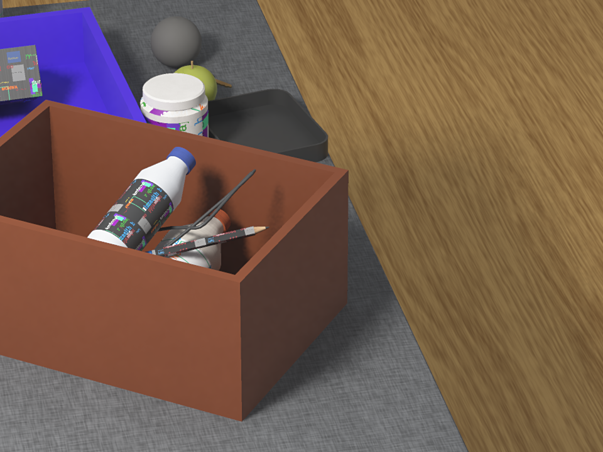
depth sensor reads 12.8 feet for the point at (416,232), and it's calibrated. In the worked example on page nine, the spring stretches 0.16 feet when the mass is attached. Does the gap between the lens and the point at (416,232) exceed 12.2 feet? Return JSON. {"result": true}
